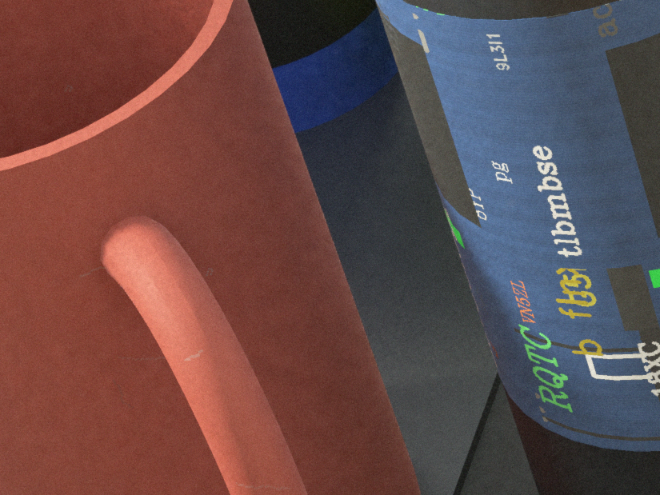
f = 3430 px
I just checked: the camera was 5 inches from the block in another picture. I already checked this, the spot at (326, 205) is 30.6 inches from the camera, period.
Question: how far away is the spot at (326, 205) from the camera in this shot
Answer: 30.6 inches.

